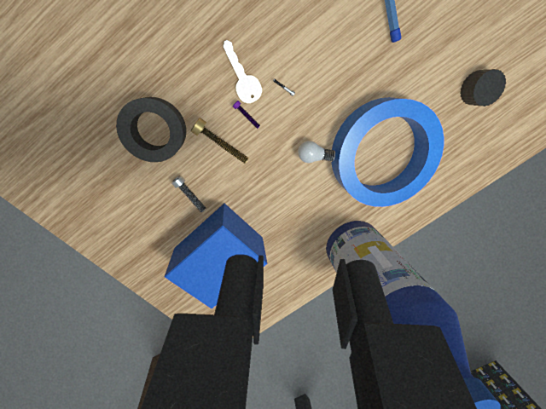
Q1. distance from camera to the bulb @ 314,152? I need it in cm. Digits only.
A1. 25.6

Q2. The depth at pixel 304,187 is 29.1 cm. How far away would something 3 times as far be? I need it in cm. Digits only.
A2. 87.3

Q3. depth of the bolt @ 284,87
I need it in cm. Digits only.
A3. 24.4

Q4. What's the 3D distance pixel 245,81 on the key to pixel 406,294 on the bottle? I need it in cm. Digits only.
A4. 22

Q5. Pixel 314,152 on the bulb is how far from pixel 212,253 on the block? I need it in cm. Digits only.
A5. 13.3

